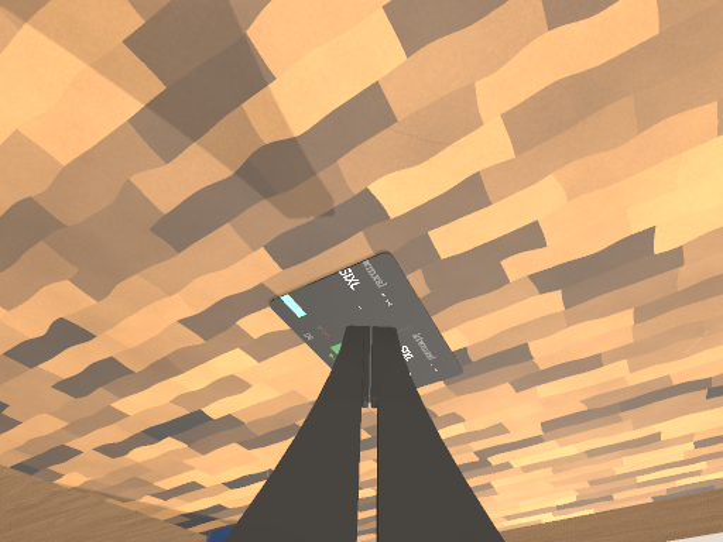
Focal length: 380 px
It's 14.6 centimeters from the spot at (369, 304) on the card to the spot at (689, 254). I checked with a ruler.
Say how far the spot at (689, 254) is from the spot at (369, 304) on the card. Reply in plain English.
Based on your figure, 14.6 centimeters.
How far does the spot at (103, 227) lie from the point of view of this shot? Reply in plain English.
The depth is 15.4 centimeters.
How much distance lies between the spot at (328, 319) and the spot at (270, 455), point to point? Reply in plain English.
I get 15.8 centimeters.
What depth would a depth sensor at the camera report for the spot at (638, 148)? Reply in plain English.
13.9 centimeters.
